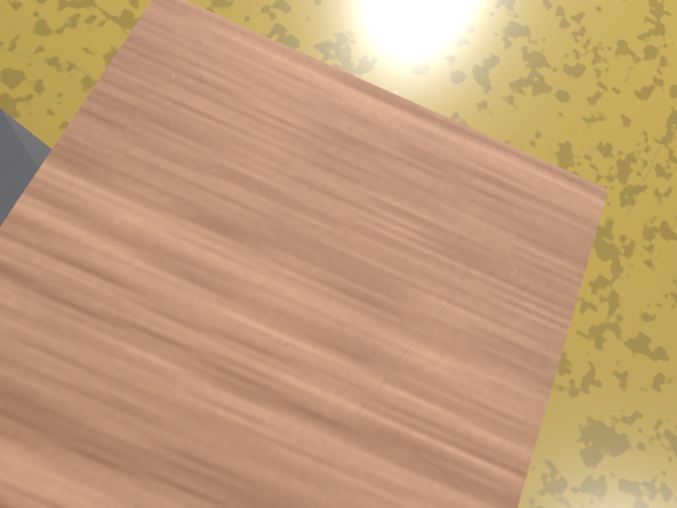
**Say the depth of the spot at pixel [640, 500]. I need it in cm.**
9.8cm

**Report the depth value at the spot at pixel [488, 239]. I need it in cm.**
4.9cm

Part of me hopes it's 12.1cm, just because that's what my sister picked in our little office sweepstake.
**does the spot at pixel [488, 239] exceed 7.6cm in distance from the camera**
no

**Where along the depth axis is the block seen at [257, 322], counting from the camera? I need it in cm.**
4.6cm

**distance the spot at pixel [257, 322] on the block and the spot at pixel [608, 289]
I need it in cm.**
9.7cm

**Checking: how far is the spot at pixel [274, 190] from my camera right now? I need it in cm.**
4.9cm

